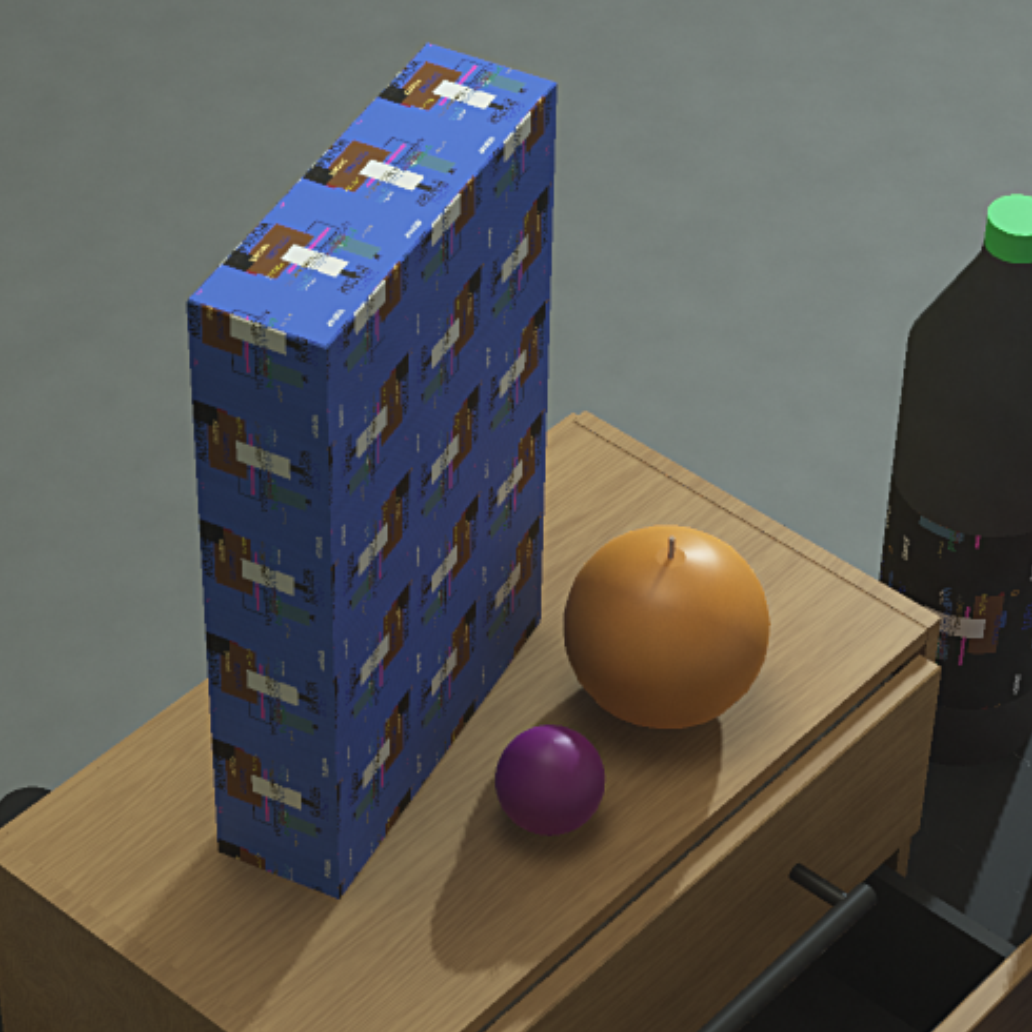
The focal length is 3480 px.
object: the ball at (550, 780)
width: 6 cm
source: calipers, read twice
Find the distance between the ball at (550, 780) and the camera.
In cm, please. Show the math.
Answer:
True size = 6.0 cm (given)
Edges: (495, 780), (603, 780)
Size in pixels = 603 - 495 = 108 px
Distance = focal length * true size / size in pixels = 3480 * 6.0 / 108 = 193.3 cm
